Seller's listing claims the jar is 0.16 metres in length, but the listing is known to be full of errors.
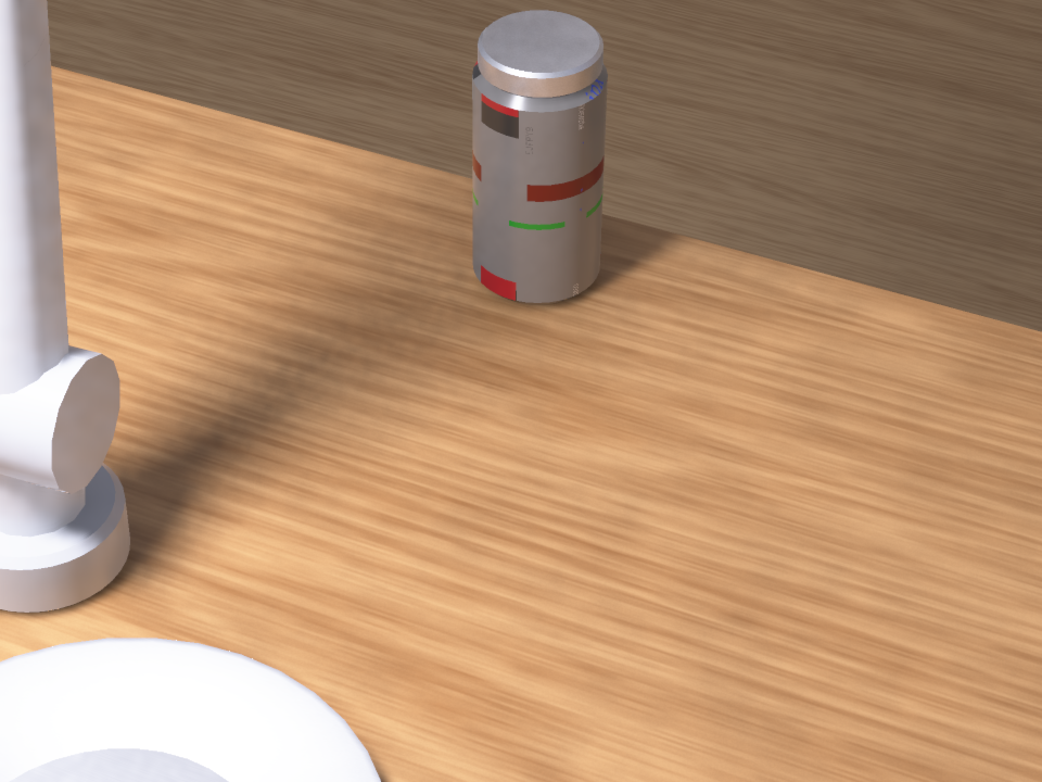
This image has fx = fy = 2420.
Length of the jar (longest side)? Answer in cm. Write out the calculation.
Depth ≈ 126.0 cm
Endpoints: (539, 10), (539, 304)
Apparent span = 304 − 10 = 294 px
True span = depth × apparent span ÷ focal length = 126.0 × 294 ÷ 2420 = 15.3 cm
